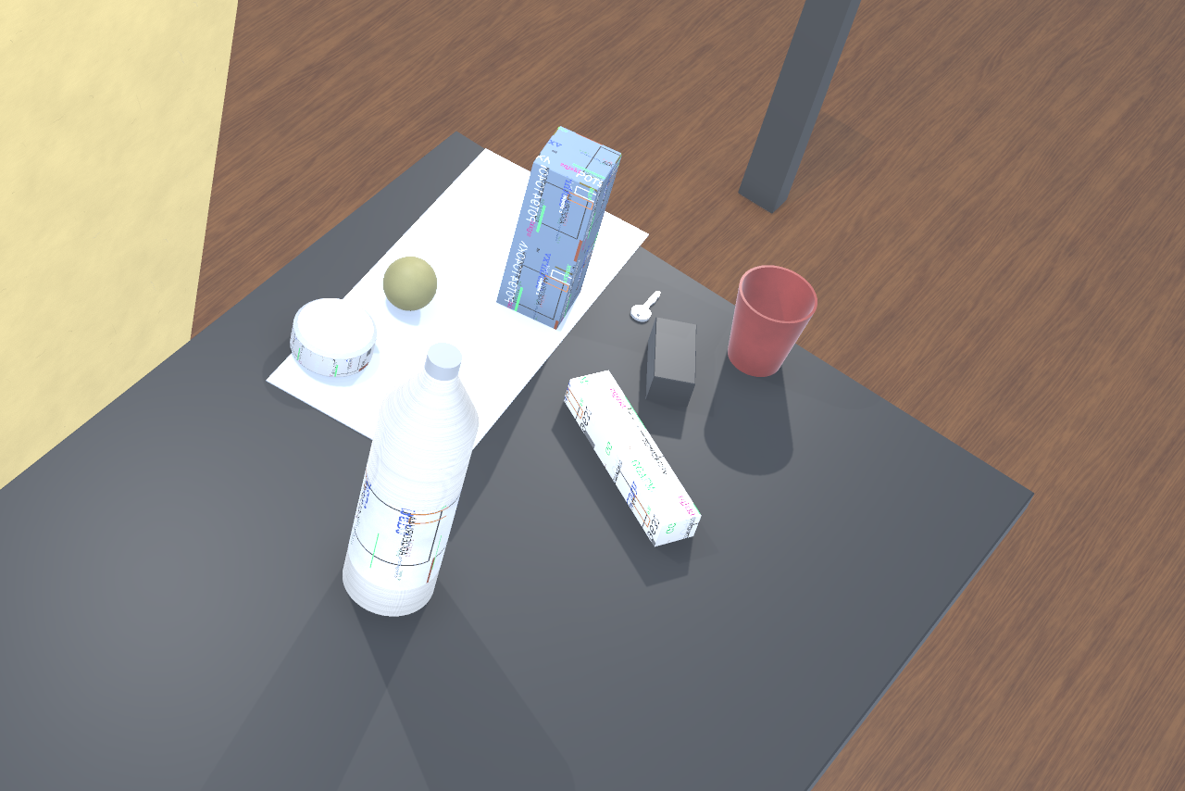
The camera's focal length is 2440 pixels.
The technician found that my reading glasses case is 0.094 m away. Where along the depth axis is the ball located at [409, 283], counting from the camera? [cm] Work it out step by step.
True span ~ 5.5 cm
Opposite edges: (391, 264), (429, 302)
Span in the image = sqrt((429 - 391)**2 + (302 - 264)**2) = 54 px
Distance from the camera = focal length * true span / span in the image = 2440 * 5.5 / 54 = 248.5 cm
